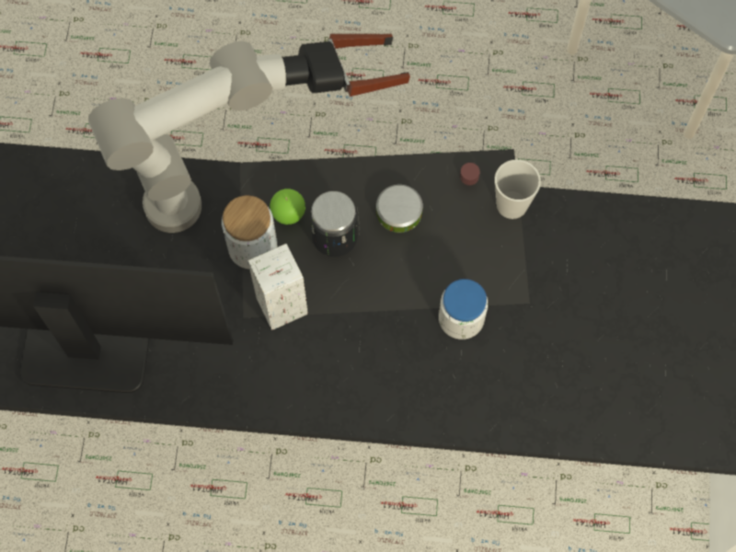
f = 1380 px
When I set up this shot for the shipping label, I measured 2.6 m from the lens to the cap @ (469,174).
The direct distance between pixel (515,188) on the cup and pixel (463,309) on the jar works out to 0.3 m.
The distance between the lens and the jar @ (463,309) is 2.4 m.
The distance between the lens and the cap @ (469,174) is 2.6 m.
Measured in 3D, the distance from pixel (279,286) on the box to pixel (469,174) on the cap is 0.5 m.
